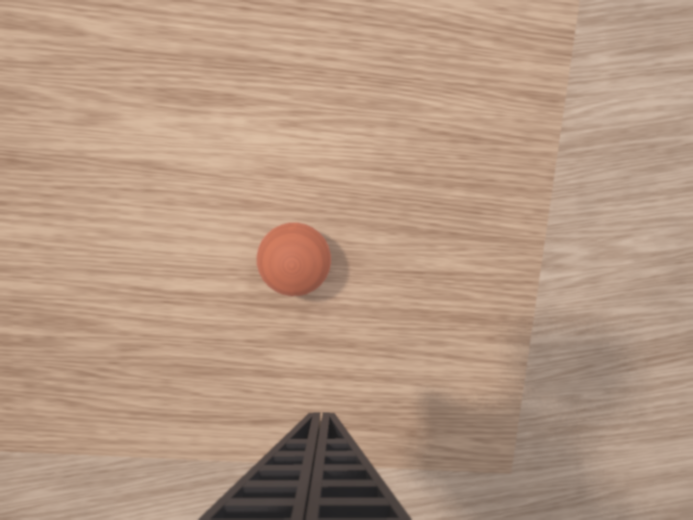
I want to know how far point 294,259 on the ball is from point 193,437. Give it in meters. 0.149 meters
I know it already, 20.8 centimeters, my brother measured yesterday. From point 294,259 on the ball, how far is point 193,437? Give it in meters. 0.208 meters
